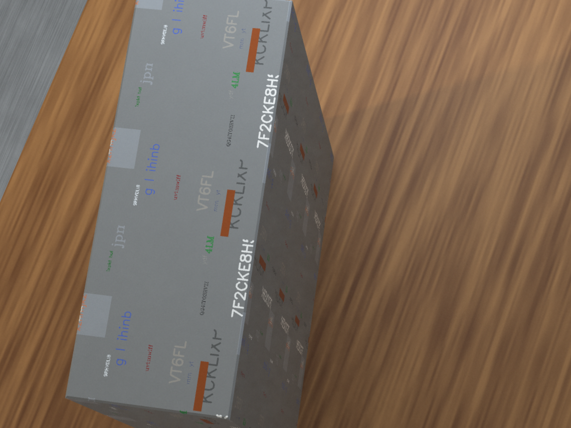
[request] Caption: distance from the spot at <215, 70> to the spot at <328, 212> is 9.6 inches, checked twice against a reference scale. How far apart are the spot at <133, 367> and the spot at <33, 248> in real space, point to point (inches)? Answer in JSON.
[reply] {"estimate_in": 11.5}
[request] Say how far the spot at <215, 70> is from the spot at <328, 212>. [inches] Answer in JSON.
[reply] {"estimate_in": 9.6}
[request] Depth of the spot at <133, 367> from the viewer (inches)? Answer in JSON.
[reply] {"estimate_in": 22}
